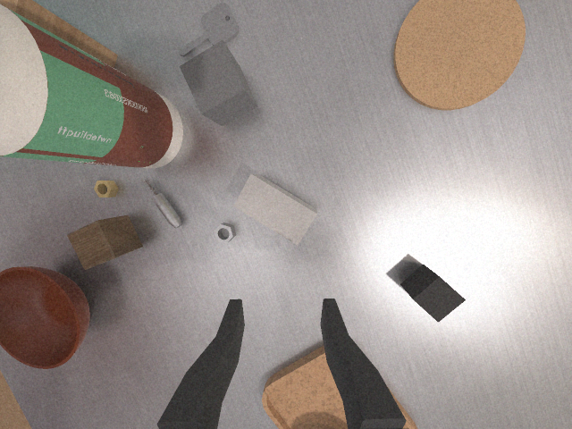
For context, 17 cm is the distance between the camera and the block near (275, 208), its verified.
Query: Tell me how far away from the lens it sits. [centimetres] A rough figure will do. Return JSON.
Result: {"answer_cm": 17}
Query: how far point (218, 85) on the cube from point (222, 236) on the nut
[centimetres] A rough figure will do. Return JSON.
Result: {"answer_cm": 12}
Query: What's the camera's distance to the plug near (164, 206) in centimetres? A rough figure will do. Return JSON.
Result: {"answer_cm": 20}
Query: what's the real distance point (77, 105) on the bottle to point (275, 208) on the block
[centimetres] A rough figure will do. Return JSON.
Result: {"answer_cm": 12}
